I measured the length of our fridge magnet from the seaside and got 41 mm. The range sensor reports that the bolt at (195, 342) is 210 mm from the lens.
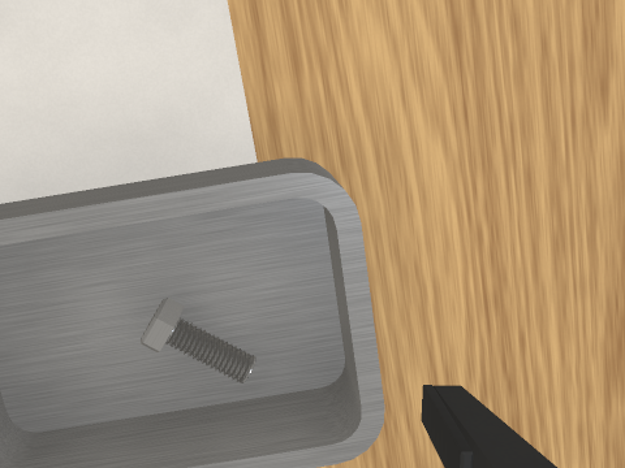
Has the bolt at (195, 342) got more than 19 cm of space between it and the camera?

Yes

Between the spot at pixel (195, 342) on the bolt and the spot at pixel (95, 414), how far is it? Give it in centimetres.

5.7 cm

